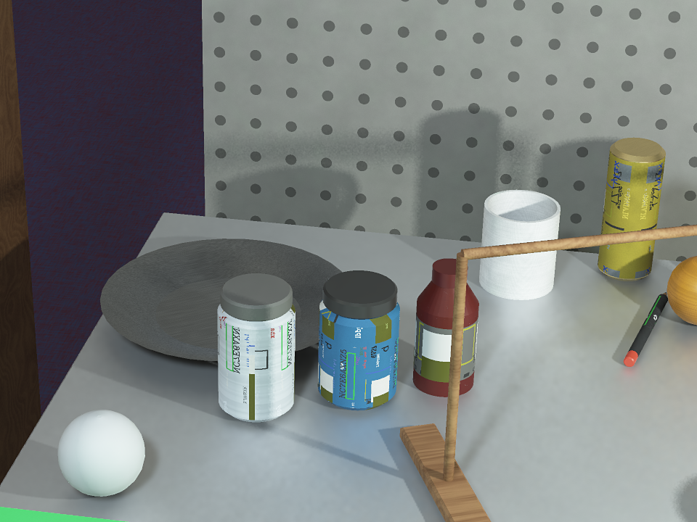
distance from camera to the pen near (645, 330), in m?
1.53
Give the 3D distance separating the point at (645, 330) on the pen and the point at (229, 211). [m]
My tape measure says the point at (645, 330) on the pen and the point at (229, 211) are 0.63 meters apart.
0.63
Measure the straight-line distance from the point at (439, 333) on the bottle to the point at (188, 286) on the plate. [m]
0.3
